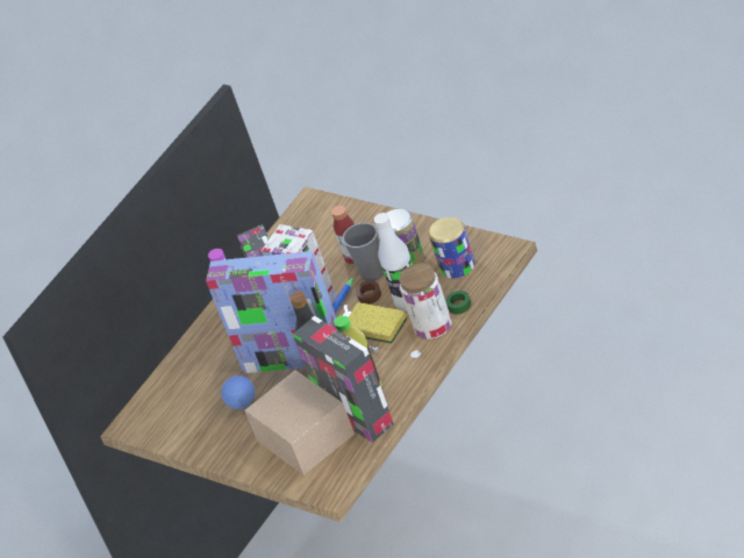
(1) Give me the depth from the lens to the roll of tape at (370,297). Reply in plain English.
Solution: The range from the camera to the roll of tape at (370,297) is 5.01 m.
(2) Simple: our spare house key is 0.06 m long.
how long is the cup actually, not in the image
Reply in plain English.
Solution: Along its longest axis, the cup measures 0.12 m.
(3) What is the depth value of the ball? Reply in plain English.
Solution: Along the camera's viewing axis, the ball is 4.85 m out.
